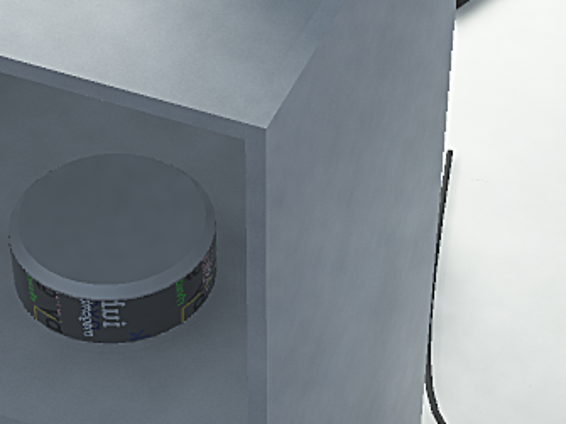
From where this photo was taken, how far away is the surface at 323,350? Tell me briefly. The surface at 323,350 sits 752 millimetres from the camera.
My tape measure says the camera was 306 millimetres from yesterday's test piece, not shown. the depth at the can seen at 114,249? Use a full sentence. The camera depth at the can seen at 114,249 is 779 millimetres.
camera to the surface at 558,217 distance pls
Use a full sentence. The z-distance from the camera to the surface at 558,217 is 1125 millimetres.
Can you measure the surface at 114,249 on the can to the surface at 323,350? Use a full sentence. Measured in 3D, the distance from the surface at 114,249 on the can to the surface at 323,350 is 96 millimetres.
